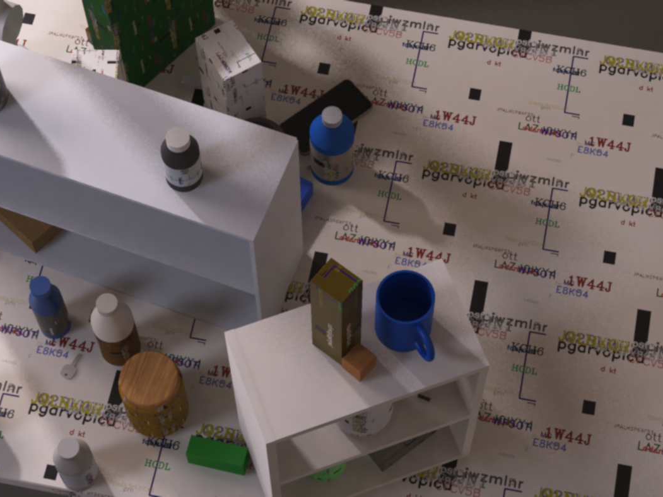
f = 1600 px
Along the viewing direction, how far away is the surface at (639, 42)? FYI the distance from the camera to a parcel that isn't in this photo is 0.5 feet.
10.9 feet, roughly.
